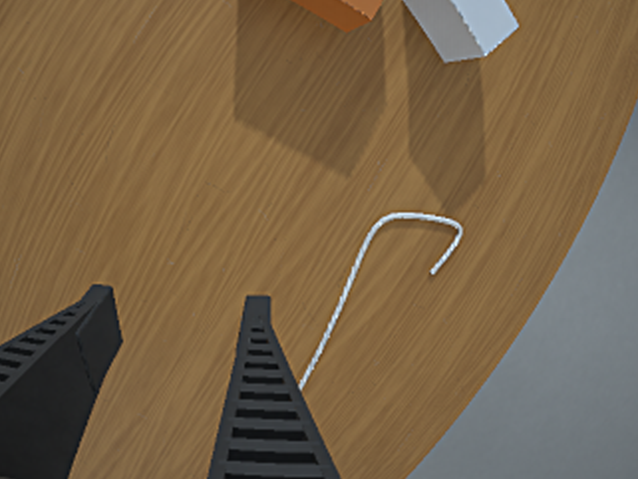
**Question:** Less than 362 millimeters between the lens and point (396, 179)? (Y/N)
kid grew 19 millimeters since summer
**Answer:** Y

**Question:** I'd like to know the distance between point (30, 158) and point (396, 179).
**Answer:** 210 millimeters

